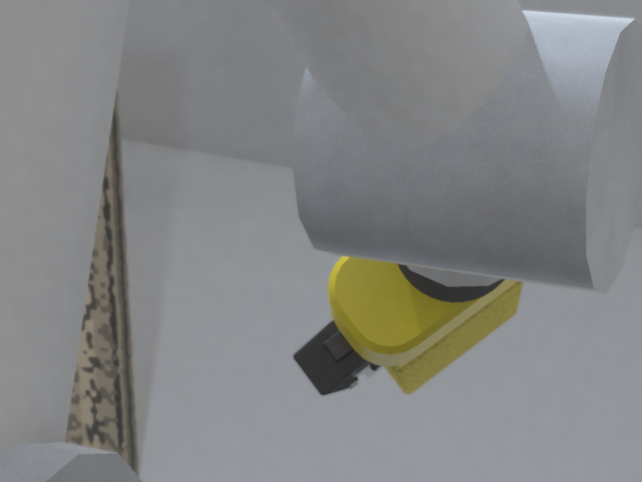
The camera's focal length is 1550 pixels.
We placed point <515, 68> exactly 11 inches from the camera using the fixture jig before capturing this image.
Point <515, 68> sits 11 inches from the camera.
